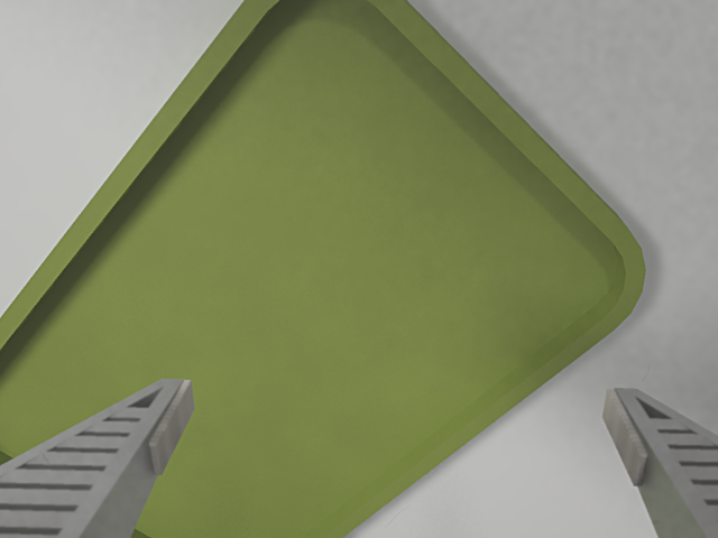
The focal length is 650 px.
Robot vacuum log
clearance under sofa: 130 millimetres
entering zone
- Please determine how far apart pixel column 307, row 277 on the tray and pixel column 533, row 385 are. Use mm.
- 94 millimetres
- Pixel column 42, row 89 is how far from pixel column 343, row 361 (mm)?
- 141 millimetres
